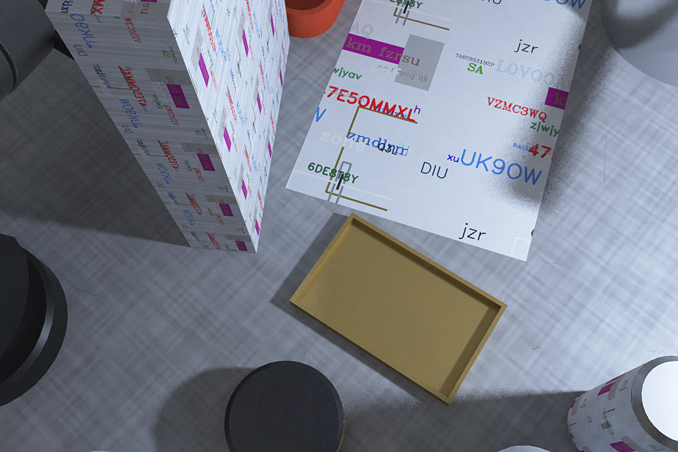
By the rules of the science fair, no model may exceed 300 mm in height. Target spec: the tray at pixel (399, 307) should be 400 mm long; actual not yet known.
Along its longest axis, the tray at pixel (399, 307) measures 144 mm.
